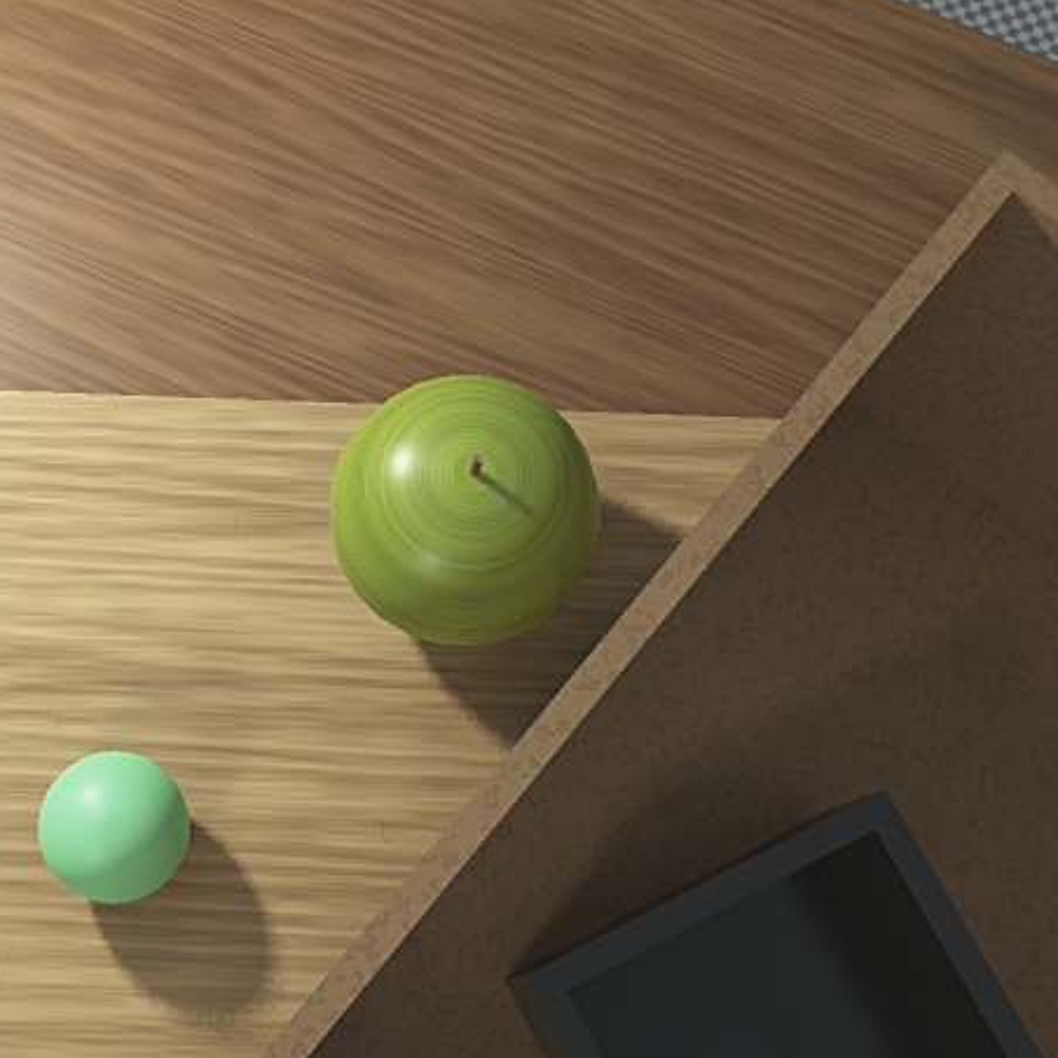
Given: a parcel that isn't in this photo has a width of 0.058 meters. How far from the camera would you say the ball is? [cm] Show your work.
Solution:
Physical size ≈ 3.7 cm
Edge pixels: (61, 880), (165, 776)
Size in the image = sqrt((165 - 61)^2 + (880 - 776)^2) = 147 px
Focal length ≈ 1570 px
Depth = focal length * physical size / size in the image = 1570 * 3.7 / 147 = 39.5 cm
